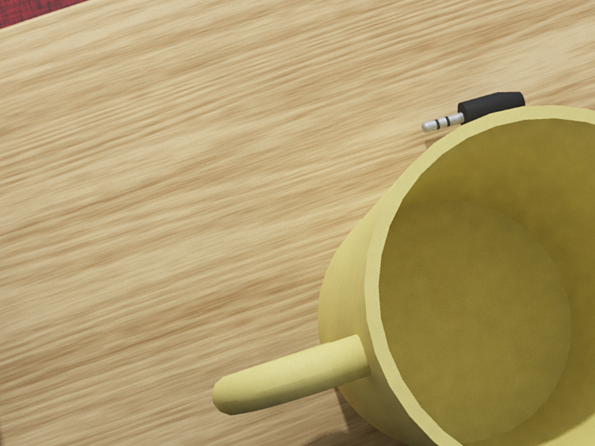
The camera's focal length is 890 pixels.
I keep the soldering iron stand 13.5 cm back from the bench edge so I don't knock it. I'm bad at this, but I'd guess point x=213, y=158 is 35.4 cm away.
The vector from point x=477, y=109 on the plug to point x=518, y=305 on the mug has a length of 6.4 cm.
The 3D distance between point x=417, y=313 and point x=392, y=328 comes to 0.9 cm.
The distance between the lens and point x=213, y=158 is 29.4 cm.
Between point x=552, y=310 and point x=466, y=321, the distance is 2.8 cm.
